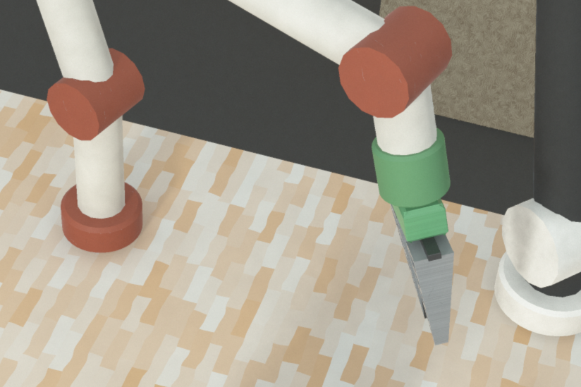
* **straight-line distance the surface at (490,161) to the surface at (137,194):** 1613 millimetres
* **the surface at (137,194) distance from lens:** 1404 millimetres
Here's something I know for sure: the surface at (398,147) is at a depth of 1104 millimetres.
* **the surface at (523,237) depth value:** 1326 millimetres
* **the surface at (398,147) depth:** 1104 millimetres
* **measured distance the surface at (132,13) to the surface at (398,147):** 2255 millimetres
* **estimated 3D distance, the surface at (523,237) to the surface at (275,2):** 382 millimetres
